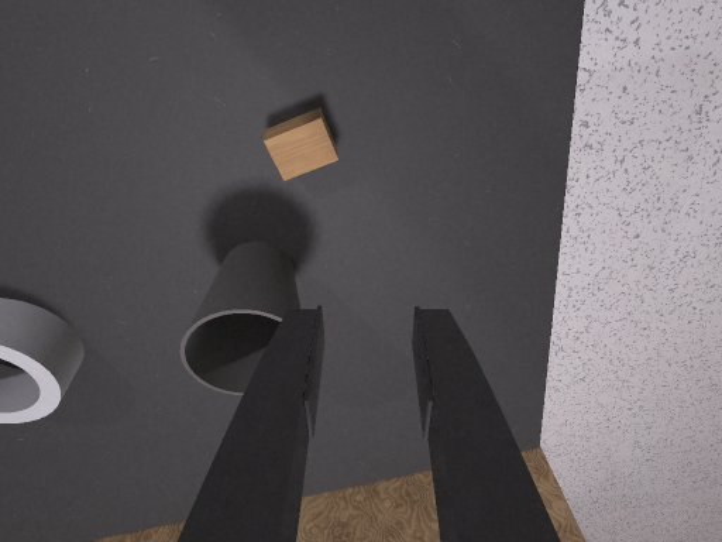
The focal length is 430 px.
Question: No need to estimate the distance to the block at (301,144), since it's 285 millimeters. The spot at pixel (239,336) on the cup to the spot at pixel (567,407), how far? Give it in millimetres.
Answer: 1844

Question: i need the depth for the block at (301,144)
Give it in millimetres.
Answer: 285

